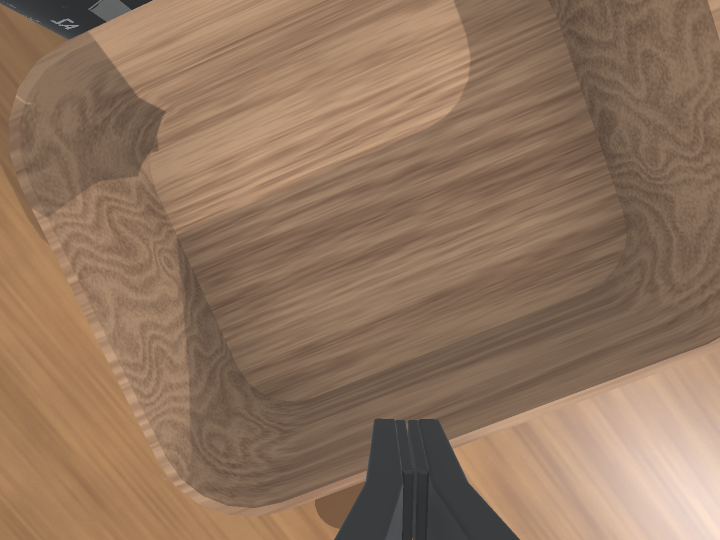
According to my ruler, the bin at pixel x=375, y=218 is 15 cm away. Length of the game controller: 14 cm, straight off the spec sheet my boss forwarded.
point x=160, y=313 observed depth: 12 cm
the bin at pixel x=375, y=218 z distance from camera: 15 cm
